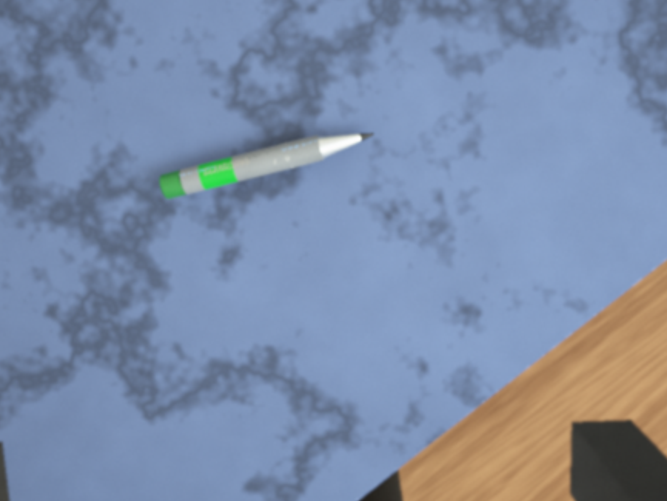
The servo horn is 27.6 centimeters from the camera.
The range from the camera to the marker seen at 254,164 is 39.7 centimeters.
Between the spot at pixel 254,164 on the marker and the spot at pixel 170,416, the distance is 18.3 centimeters.
